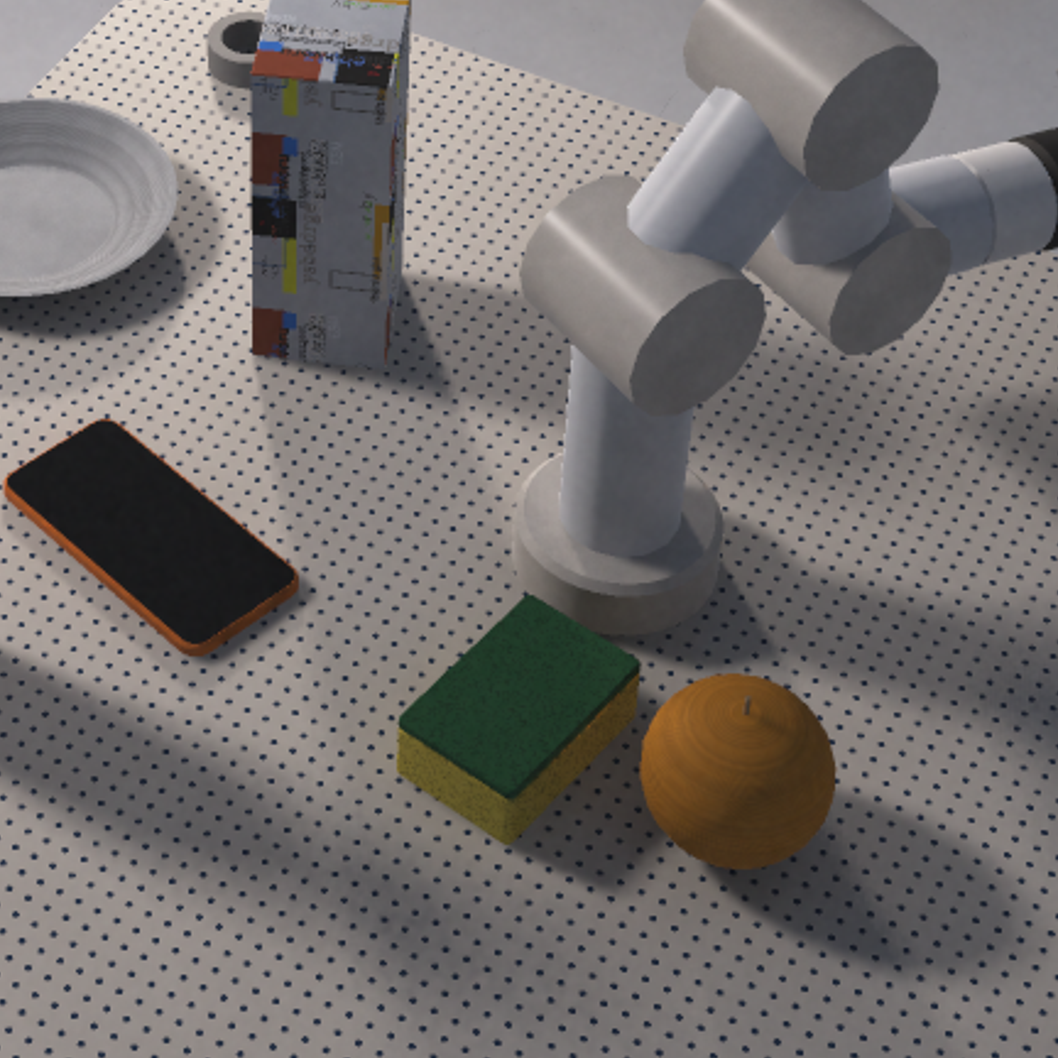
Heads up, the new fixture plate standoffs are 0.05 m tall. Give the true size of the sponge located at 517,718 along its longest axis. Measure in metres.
0.1

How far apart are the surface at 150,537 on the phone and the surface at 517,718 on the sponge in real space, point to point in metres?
0.22

